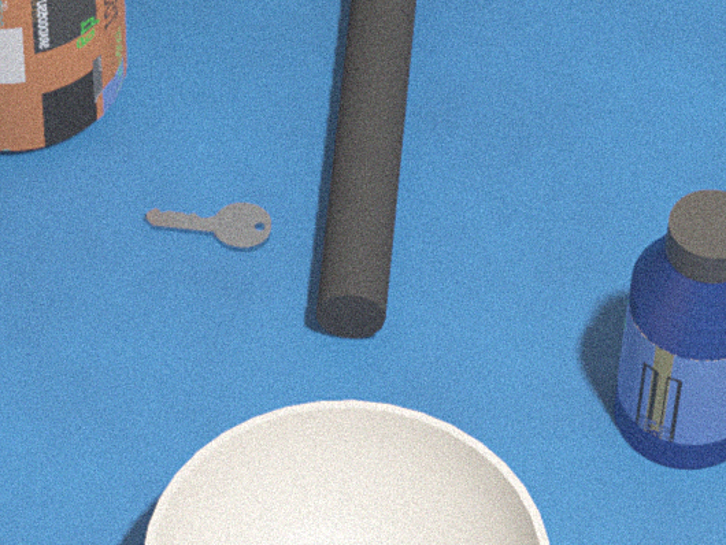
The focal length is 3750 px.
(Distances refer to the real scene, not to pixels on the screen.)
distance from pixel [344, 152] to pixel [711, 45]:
0.16 meters.
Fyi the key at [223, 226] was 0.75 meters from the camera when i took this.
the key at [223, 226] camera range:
0.75 meters.
